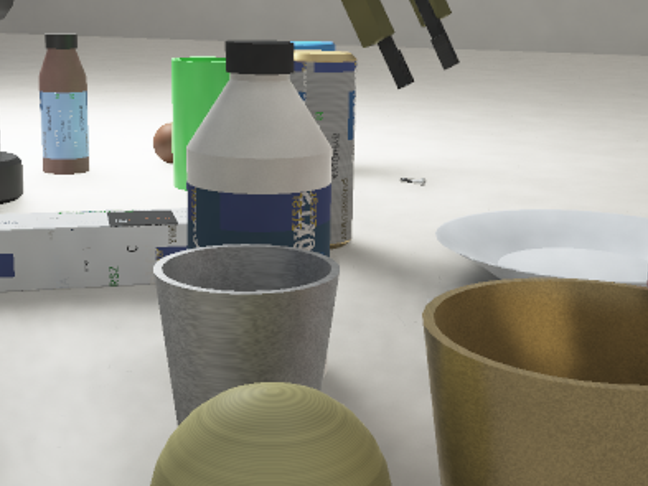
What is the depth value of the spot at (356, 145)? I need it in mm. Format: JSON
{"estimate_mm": 1170}
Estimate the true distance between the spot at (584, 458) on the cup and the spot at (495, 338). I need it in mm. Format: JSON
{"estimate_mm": 74}
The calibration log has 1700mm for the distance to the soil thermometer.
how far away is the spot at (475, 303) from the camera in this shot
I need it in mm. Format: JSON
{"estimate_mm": 289}
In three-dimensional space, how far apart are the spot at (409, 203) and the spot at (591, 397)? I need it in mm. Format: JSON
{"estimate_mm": 634}
